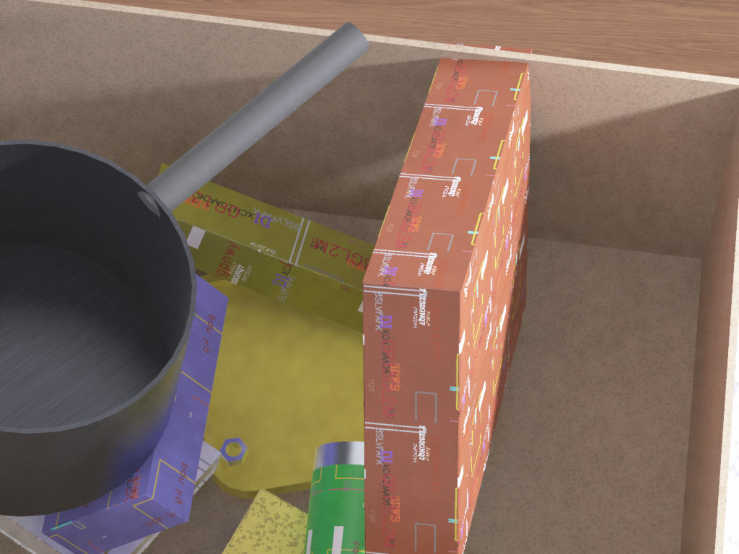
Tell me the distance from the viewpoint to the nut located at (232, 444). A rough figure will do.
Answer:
198 cm
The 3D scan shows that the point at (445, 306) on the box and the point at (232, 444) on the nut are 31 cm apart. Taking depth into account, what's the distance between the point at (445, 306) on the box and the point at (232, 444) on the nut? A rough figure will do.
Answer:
31 cm
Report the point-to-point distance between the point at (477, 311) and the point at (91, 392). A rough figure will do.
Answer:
24 cm
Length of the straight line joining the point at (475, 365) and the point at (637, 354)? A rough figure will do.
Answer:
29 cm
